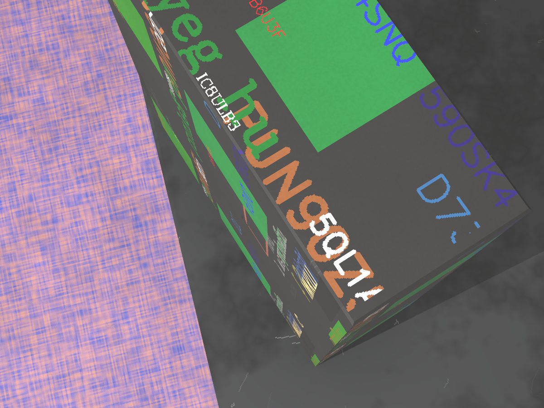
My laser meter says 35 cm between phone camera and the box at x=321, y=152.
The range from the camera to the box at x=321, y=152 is 35 cm.
